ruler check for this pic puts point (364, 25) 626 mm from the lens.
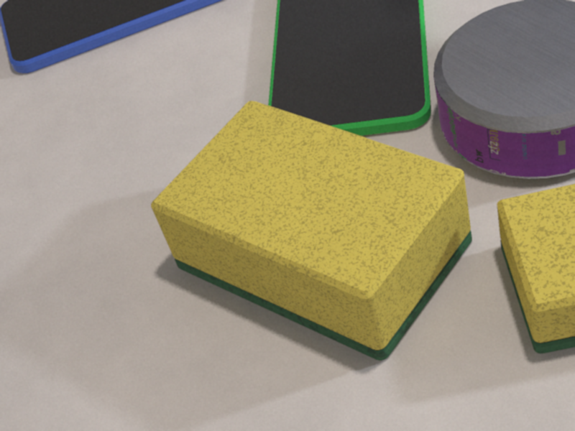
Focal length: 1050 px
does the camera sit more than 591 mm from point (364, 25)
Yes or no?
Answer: Yes.
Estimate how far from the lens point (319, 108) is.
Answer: ~583 mm.
